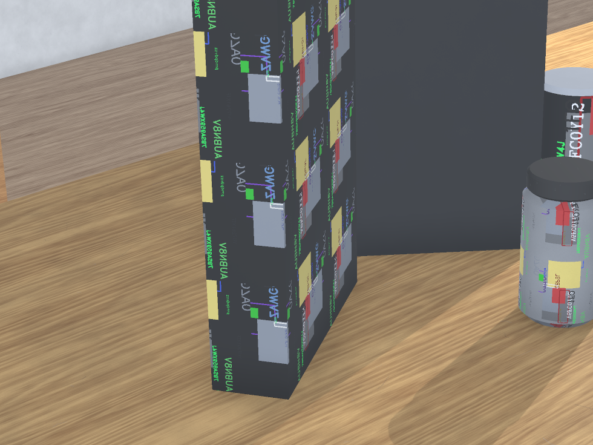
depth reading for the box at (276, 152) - 35.5 inches.
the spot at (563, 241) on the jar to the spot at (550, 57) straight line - 28.3 inches.
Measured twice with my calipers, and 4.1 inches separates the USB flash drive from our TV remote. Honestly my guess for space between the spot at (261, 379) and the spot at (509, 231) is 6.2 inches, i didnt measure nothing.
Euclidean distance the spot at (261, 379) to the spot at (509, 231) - 12.3 inches.
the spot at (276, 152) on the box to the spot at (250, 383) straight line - 6.8 inches.
